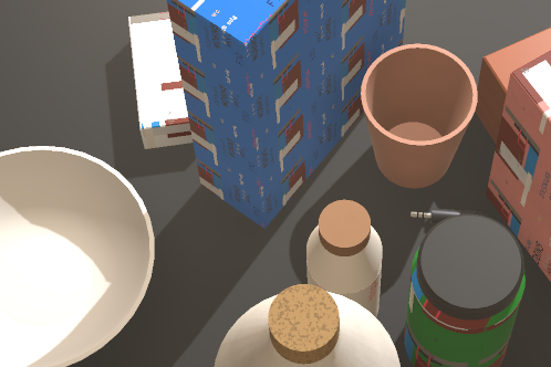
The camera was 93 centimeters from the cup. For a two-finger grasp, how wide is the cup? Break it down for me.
Distance = 93.0 cm, as given
Edge pixels: (369, 127), (476, 100)
Span in the image = sqrt((476 - 369)^2 + (127 - 100)^2) = 110 px
Focal length ≈ 1480 px
True span = distance * span in the image / focal length = 93.0 * 110 / 1480 = 6.9 cm
